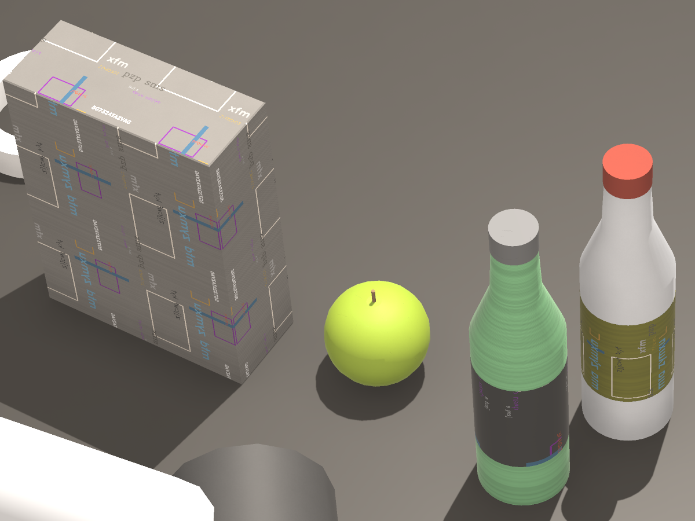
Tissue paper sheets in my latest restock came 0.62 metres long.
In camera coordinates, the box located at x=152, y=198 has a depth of 1.9 metres.
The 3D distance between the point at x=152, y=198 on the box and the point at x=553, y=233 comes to 0.32 metres.
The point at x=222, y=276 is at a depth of 1.91 metres.
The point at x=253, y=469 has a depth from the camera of 1.35 metres.
